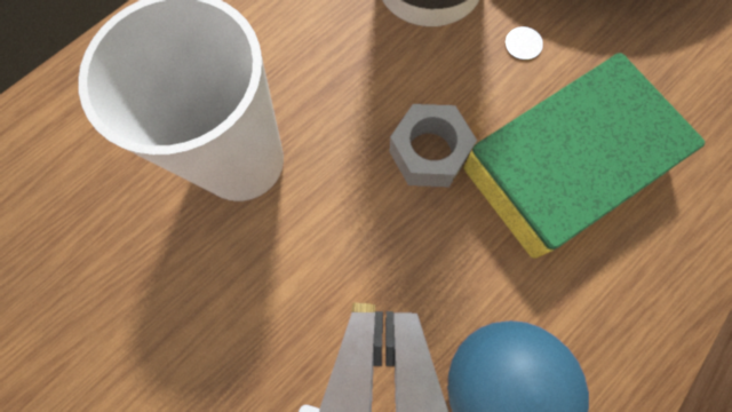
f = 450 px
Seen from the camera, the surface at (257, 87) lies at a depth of 6 inches.
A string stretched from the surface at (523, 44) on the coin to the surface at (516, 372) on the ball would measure 7 inches.
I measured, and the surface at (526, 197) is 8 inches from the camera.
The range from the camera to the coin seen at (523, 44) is 10 inches.
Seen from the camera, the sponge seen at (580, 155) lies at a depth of 8 inches.
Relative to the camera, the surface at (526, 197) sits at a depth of 8 inches.
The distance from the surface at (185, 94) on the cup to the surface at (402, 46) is 5 inches.
